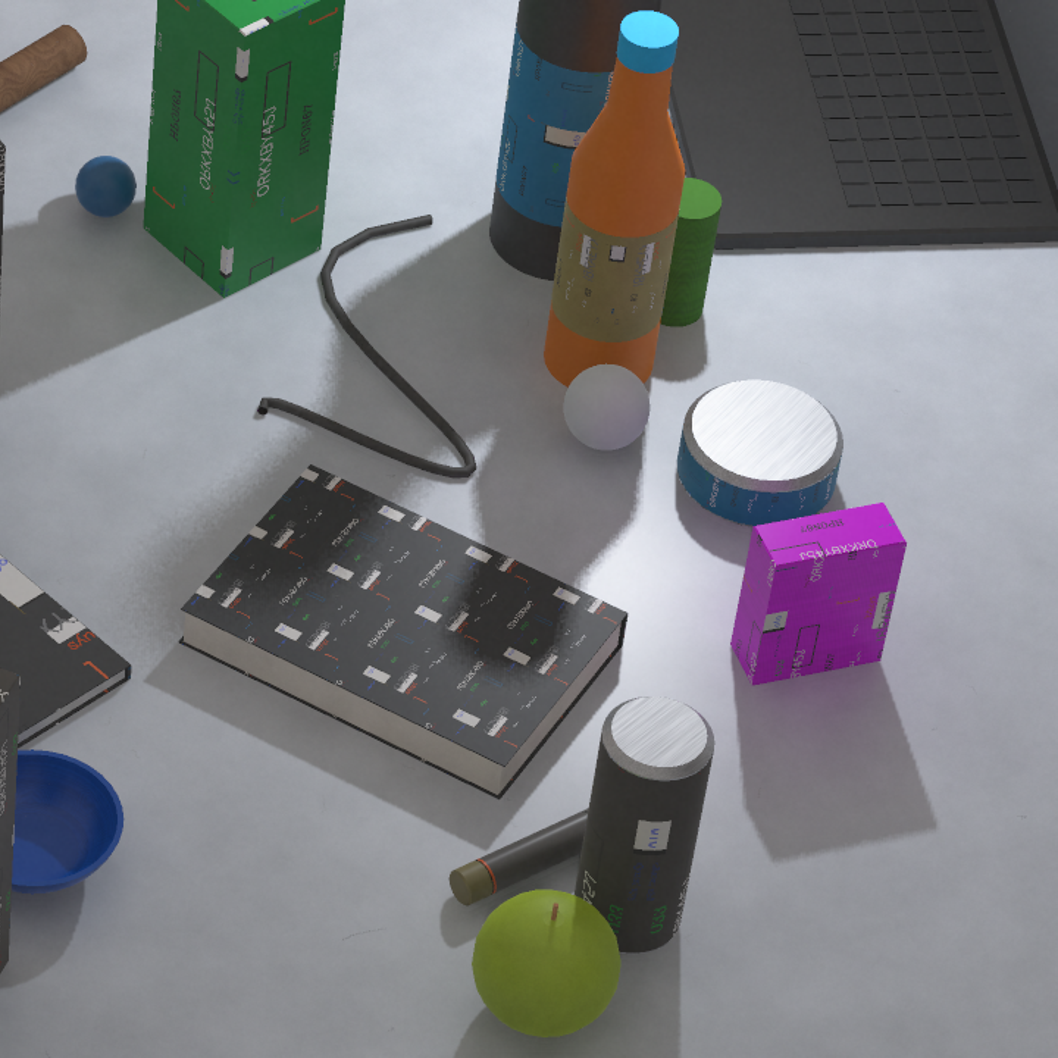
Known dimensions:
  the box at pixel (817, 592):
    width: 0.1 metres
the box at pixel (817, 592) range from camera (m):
3.01
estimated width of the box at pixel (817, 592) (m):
0.1
